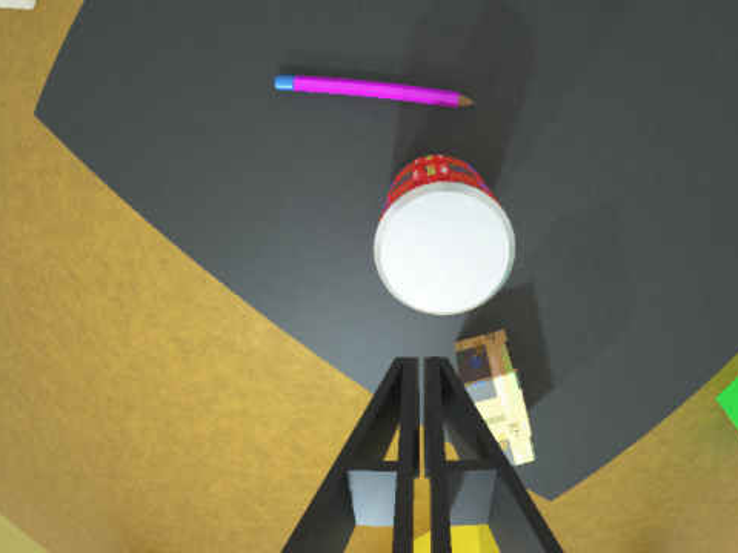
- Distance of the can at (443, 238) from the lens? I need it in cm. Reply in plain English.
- The camera is separated from the can at (443, 238) by 21.4 cm.
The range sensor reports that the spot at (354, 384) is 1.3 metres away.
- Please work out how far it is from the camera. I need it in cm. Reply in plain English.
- Along the camera's viewing axis, the spot at (354, 384) is 130 cm out.
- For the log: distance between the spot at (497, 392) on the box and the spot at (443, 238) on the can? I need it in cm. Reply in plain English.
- As the crow flies, the spot at (497, 392) on the box to the spot at (443, 238) on the can is 14.9 cm.
